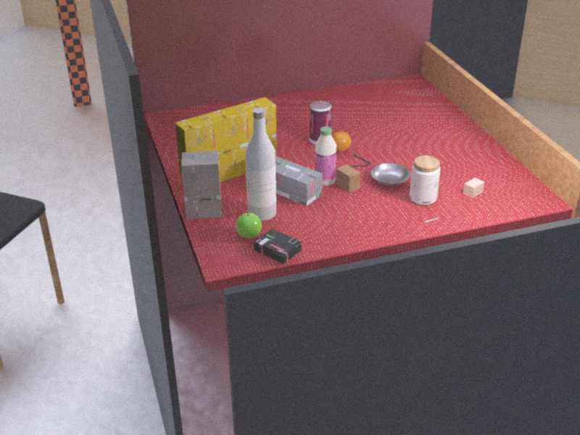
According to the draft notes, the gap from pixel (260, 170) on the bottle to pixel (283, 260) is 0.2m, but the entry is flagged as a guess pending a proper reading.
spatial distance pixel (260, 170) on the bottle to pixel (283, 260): 0.24m.
